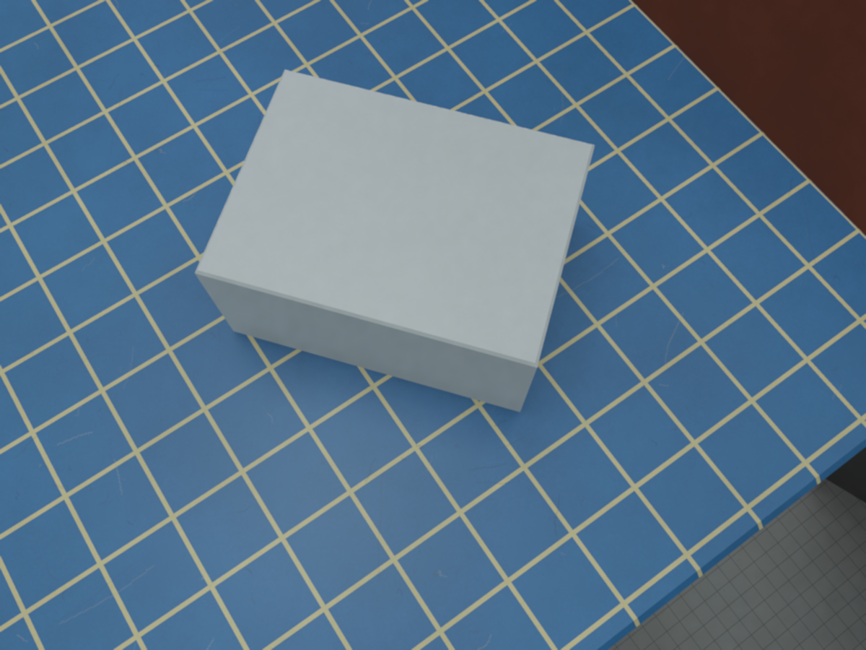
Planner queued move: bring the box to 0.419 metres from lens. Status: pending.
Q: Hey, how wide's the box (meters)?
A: Approx. 0.093 metres.
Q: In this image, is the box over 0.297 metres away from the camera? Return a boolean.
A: False
